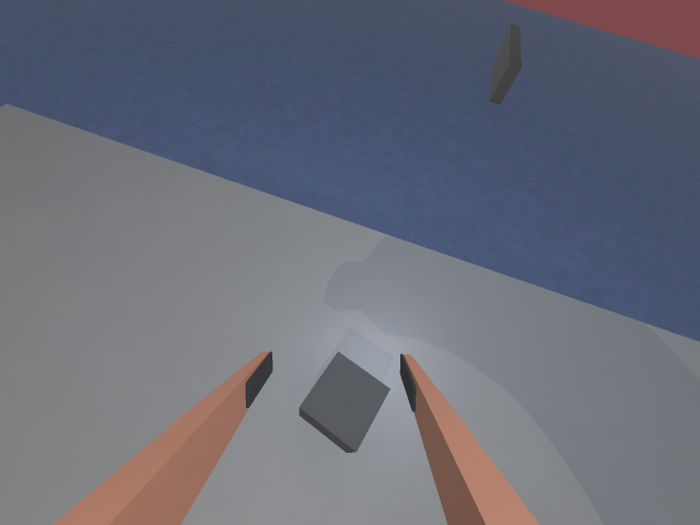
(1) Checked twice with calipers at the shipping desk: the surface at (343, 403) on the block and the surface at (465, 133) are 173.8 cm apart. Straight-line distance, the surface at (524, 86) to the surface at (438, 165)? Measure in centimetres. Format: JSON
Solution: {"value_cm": 122.7}
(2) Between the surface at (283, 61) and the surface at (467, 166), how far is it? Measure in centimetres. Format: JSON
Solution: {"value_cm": 122.8}
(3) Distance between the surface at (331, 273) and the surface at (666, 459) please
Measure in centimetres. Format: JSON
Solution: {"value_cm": 33.2}
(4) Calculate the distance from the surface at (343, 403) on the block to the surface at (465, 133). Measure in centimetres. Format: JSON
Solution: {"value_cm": 173.8}
